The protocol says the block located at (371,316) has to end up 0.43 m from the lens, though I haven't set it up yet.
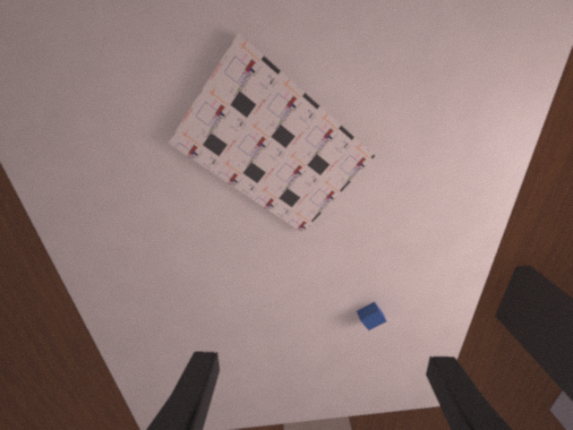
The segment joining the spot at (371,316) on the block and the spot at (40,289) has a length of 1.514 m.
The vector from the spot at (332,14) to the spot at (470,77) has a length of 0.189 m.
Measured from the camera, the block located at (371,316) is 0.52 m away.
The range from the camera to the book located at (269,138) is 0.37 m.
